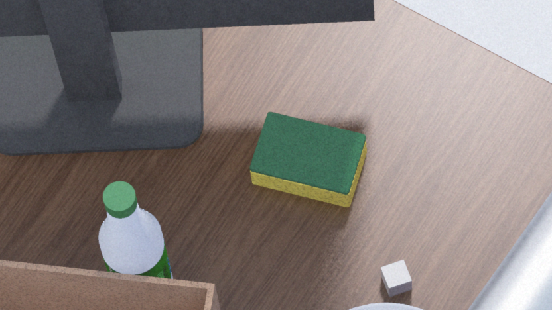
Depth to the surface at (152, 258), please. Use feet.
8.6 feet
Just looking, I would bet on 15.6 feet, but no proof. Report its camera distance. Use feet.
8.6 feet
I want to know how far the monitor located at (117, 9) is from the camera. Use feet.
8.8 feet
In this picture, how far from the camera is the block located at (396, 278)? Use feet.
8.9 feet
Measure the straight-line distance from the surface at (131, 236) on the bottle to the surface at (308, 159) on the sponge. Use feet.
0.8 feet
